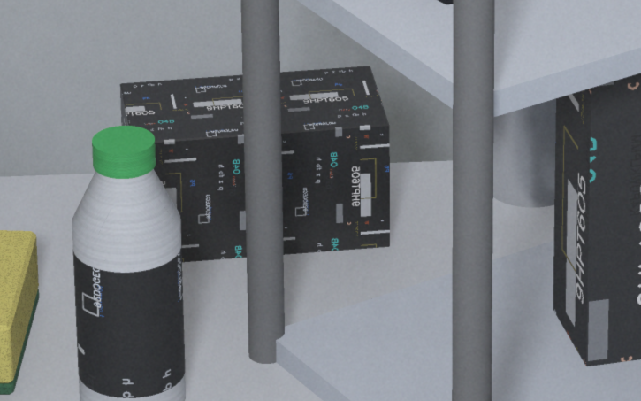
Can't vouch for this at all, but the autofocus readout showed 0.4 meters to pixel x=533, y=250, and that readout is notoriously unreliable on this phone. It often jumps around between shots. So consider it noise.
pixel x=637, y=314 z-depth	2.2 meters.
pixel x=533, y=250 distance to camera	2.3 meters.
